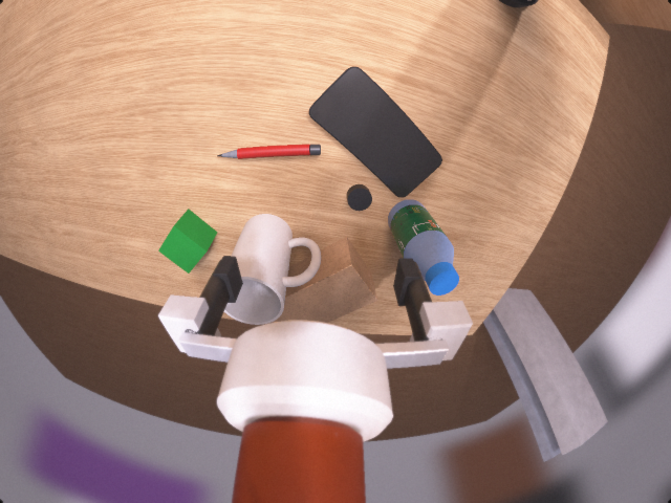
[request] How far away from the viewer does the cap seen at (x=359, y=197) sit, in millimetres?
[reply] 285
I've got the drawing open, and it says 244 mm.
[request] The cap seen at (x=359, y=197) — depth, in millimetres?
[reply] 244
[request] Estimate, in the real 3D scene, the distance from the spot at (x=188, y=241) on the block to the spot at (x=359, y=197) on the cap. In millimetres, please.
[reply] 175
